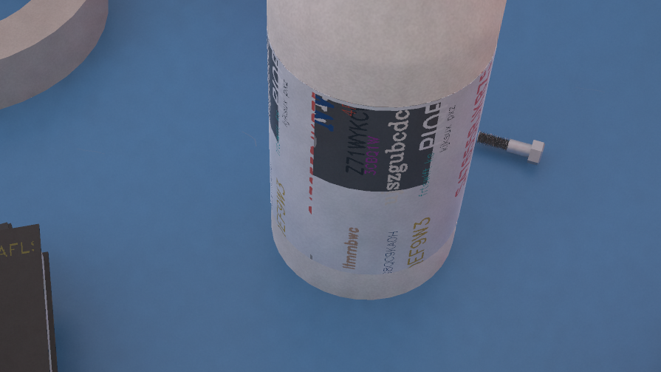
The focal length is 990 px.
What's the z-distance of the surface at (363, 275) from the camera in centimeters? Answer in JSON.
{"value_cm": 31.4}
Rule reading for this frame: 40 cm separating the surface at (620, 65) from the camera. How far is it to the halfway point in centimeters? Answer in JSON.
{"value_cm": 20}
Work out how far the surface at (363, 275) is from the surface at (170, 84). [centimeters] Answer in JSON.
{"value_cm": 12.1}
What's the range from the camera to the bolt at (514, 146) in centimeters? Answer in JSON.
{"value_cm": 36.4}
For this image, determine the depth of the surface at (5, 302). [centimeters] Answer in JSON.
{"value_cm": 28.1}
